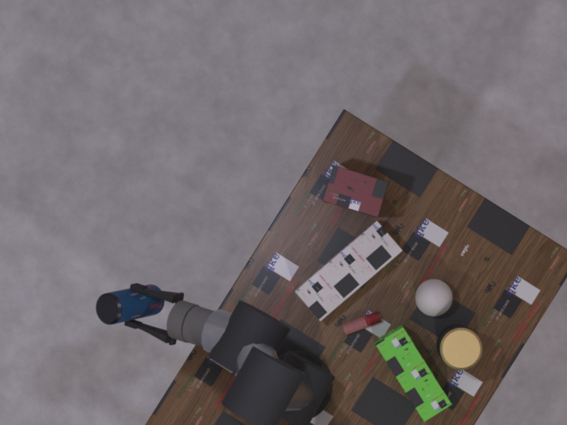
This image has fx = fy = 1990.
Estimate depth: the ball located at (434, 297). 11.6 ft
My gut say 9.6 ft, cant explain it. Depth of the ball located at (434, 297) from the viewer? 11.6 ft
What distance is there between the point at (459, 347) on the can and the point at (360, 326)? 0.6 ft
